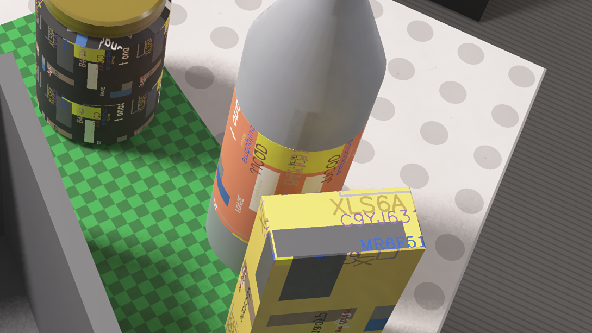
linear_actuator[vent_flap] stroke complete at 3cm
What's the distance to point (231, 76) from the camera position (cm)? 87cm
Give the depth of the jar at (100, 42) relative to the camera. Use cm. 72.9cm
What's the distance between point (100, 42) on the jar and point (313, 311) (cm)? 20.3cm
